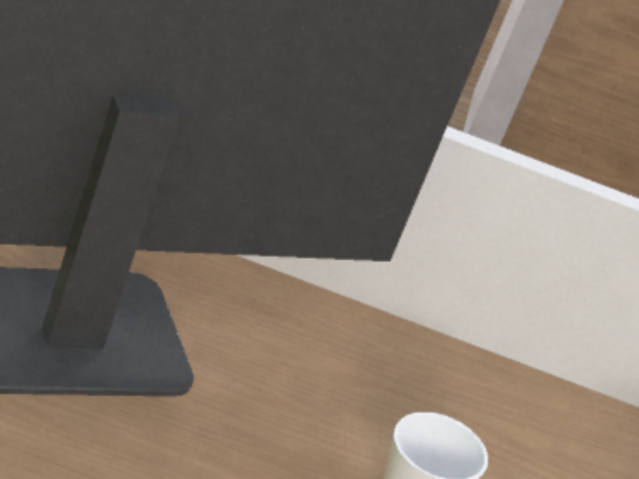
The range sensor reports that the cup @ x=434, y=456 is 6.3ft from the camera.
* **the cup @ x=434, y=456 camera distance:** 6.3ft
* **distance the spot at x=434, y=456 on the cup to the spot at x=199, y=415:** 0.7ft
